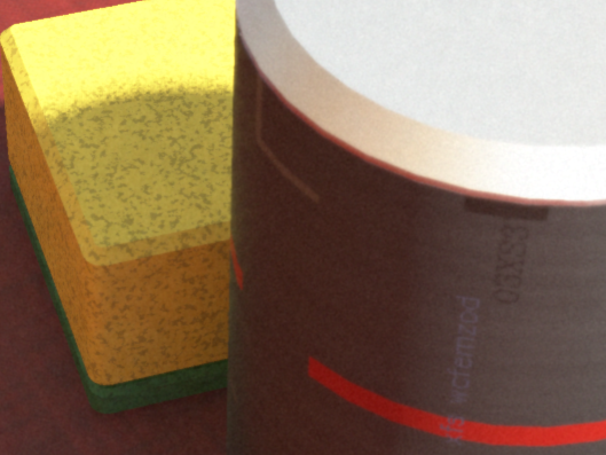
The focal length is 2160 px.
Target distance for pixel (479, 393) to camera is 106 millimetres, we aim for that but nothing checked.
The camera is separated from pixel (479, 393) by 266 millimetres.
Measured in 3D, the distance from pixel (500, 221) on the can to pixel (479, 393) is 29 millimetres.
